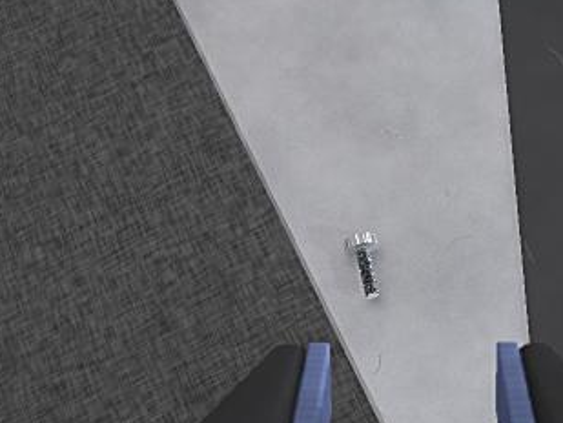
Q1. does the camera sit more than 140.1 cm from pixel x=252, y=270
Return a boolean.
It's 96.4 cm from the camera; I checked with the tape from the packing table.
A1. False.

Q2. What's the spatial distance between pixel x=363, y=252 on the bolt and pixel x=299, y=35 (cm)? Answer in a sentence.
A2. In the real scene, pixel x=363, y=252 on the bolt and pixel x=299, y=35 are separated by 10.1 cm, point to point.

